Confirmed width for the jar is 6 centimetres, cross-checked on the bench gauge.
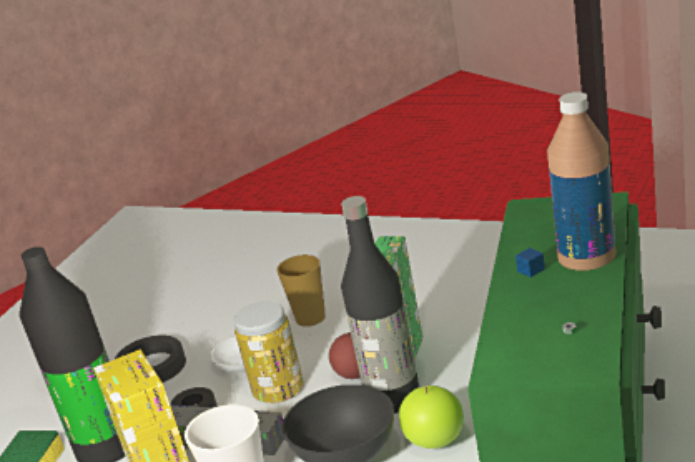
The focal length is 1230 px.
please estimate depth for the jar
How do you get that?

Physical span ~ 6.0 cm (from the question)
Endpoints: (242, 358), (294, 345)
Span in pixels = sqrt((294 - 242)**2 + (358 - 345)**2) = 54 px
Depth = focal length * physical span / span in pixels = 1230 * 6.0 / 54 = 136.7 cm
